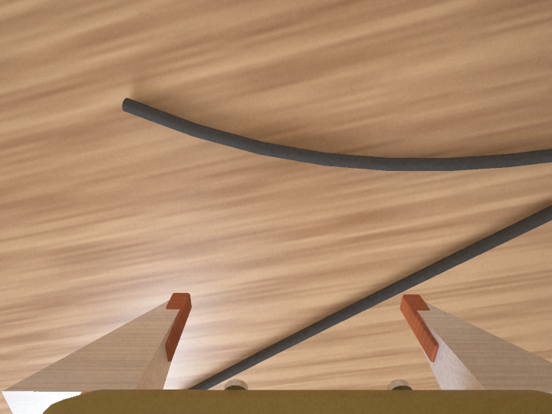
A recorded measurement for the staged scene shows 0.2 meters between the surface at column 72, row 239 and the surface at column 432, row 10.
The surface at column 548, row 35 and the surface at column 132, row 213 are 0.2 meters apart.
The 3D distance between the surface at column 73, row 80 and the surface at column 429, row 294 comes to 0.21 meters.
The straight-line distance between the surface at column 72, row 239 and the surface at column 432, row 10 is 0.2 meters.
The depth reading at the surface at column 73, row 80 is 0.12 meters.
